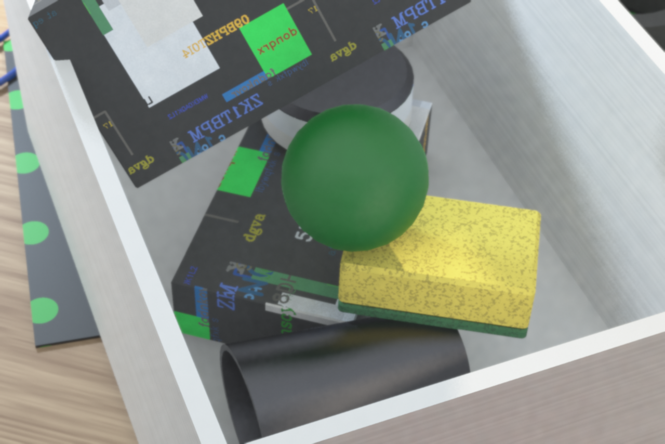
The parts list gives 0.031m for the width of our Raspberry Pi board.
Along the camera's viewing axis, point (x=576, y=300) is 0.711m out.
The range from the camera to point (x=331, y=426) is 0.448m.
